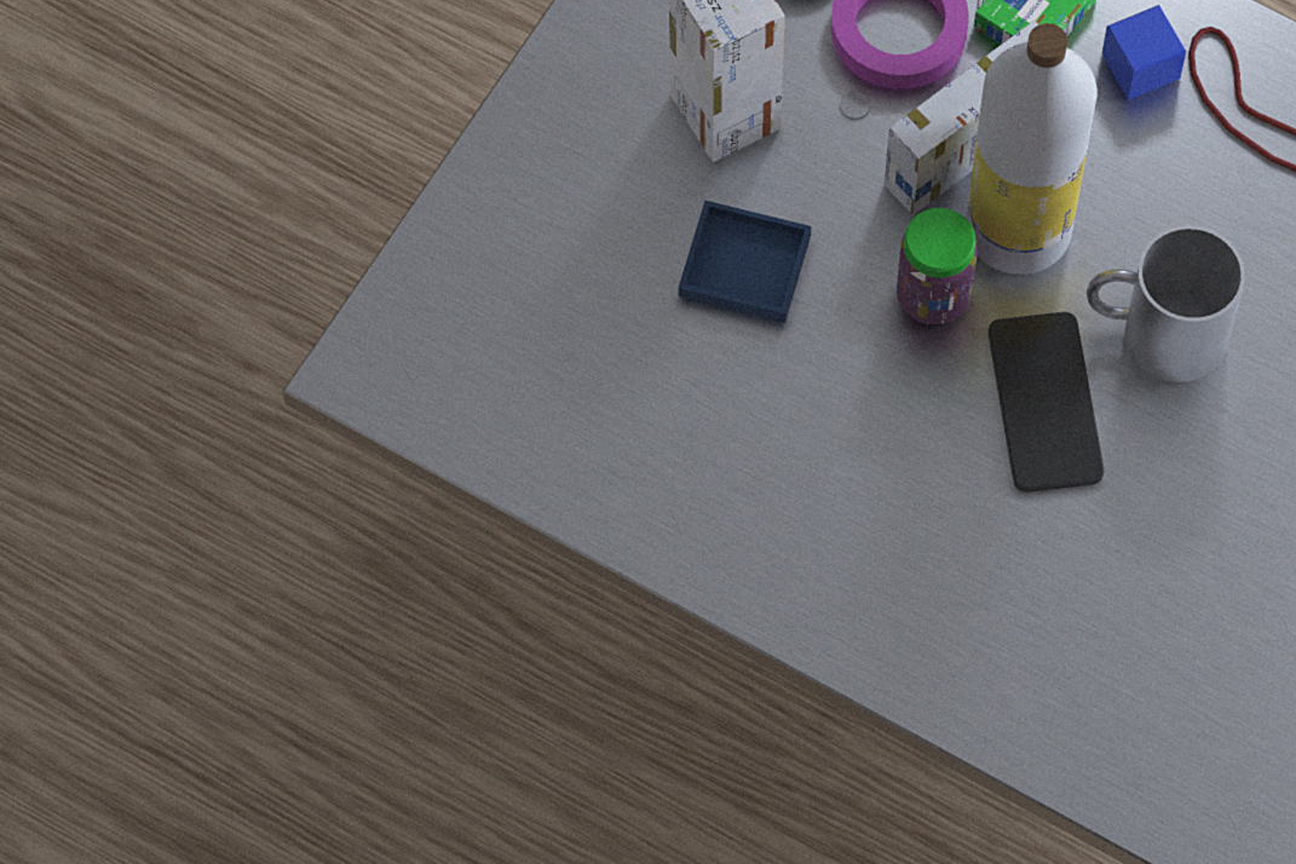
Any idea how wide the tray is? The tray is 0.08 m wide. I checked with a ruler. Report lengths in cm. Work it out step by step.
Real span = 8.0 cm (as stated)
Answer: 8.0 cm
